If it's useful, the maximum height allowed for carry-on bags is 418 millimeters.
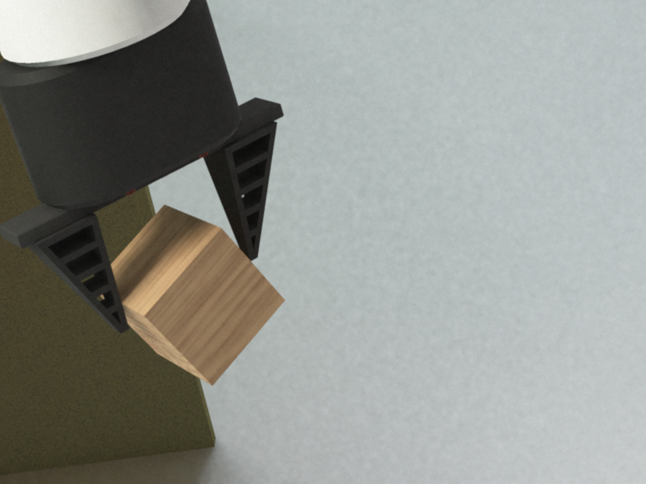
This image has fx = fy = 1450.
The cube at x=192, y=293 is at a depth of 570 millimeters.
